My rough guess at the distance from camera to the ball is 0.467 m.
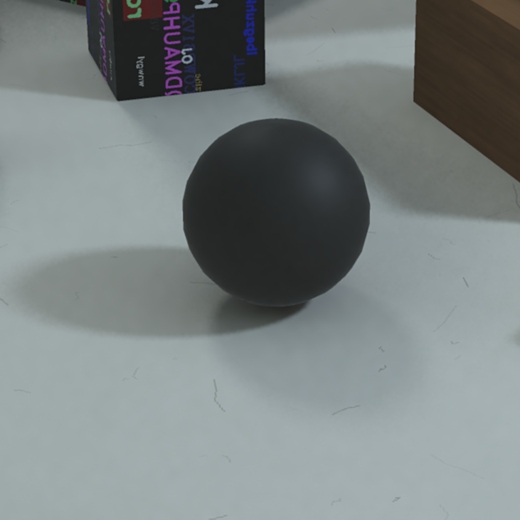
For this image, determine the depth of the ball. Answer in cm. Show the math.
Actual size: about 6.5 cm
Edge pixels: (183, 212), (369, 212)
Size in the image = 369 - 183 = 186 px
Focal length: about 1730 px
Distance from the camera = focal length * actual size / size in the image = 1730 * 6.5 / 186 = 60.5 cm
